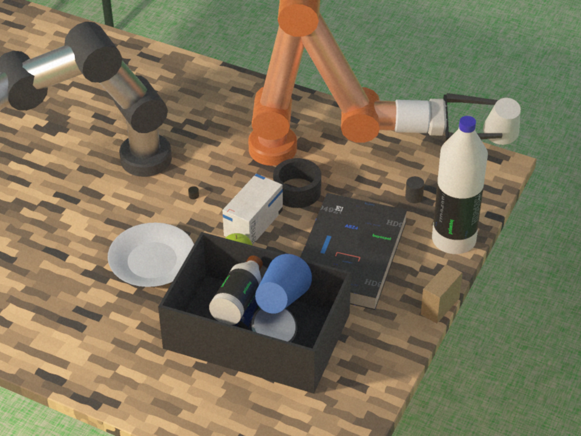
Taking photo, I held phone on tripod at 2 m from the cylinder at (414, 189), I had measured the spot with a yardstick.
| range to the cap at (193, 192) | 2 m |
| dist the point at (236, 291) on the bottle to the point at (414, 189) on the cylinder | 0.4 m |
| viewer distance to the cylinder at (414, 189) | 2 m |
